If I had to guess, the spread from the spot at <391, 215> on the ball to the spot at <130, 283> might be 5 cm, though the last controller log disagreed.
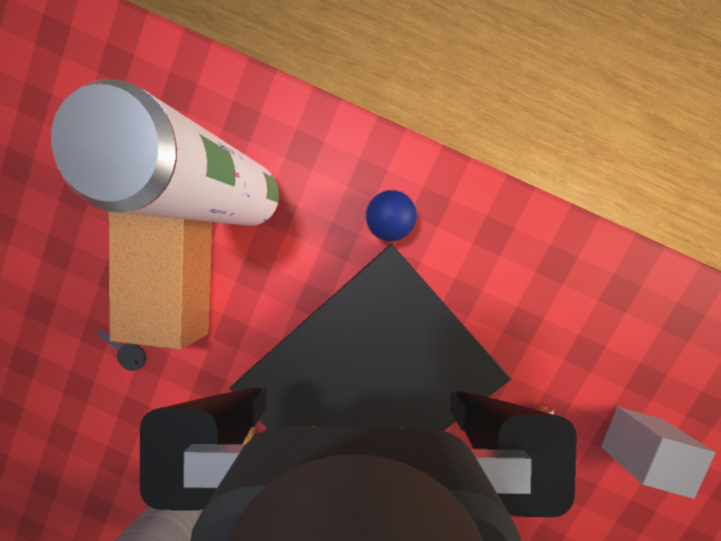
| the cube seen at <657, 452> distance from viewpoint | 21.2 cm |
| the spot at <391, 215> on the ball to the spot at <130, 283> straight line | 20.8 cm |
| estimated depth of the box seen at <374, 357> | 23.5 cm |
